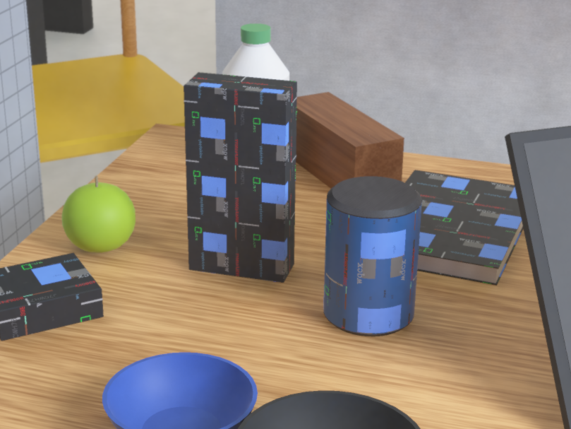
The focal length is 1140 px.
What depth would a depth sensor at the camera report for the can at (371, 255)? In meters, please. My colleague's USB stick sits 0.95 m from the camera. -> About 0.868 m.
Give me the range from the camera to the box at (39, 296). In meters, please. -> About 0.9 m.
